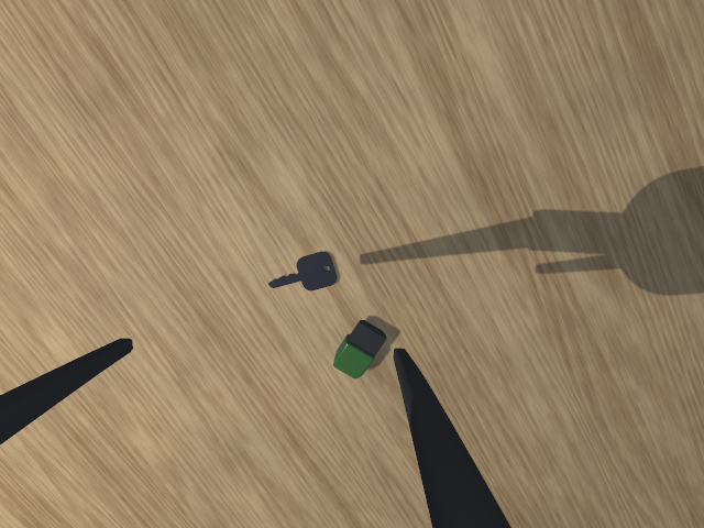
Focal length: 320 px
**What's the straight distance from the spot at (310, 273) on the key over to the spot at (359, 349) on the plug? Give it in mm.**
The straight-line distance between the spot at (310, 273) on the key and the spot at (359, 349) on the plug is 65 mm.

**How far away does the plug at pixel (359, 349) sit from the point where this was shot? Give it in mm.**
The plug at pixel (359, 349) has a depth from the camera of 234 mm.

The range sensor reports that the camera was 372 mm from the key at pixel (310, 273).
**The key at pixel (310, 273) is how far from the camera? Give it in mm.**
The key at pixel (310, 273) has a depth from the camera of 372 mm.

